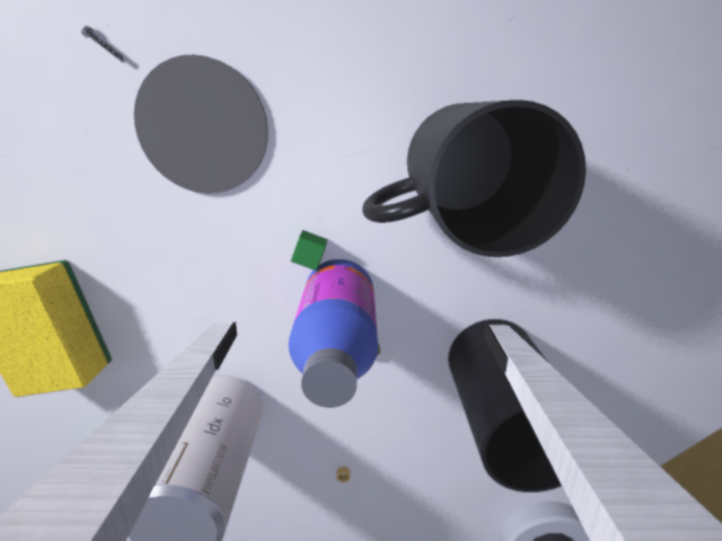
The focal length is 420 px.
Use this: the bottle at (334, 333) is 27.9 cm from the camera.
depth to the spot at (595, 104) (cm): 33.9
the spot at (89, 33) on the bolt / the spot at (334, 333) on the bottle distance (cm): 28.9
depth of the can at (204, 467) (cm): 32.4
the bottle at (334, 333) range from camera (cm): 27.9
